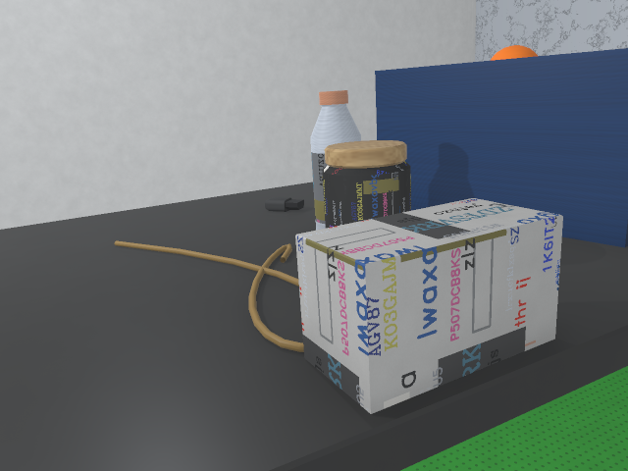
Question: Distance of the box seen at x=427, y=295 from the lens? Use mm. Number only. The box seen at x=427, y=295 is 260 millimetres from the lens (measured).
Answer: 260

